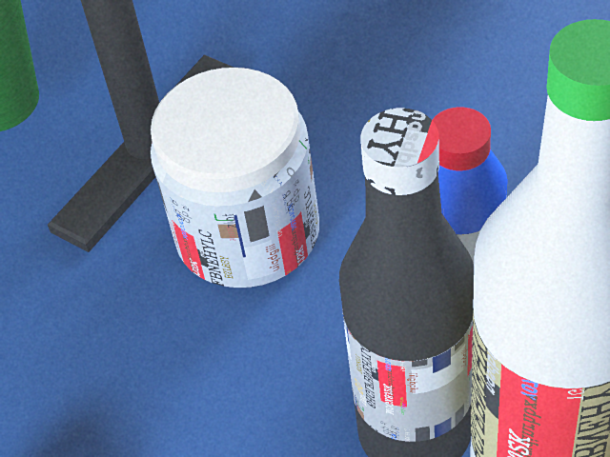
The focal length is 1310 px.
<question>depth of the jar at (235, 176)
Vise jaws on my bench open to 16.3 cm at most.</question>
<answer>About 66.9 cm.</answer>
